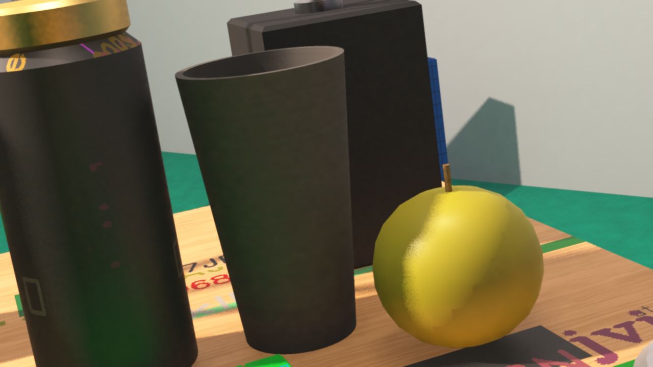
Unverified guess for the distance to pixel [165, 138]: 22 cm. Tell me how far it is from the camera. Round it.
430 cm.
